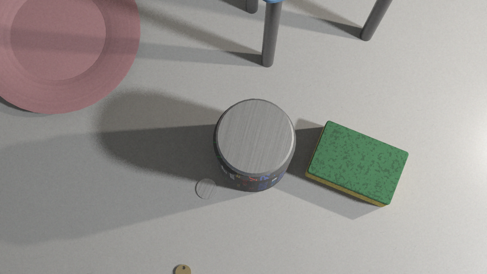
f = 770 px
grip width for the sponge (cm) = 6.9
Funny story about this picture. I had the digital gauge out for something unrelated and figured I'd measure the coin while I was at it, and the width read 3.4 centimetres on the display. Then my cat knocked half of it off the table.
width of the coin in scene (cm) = 3.4
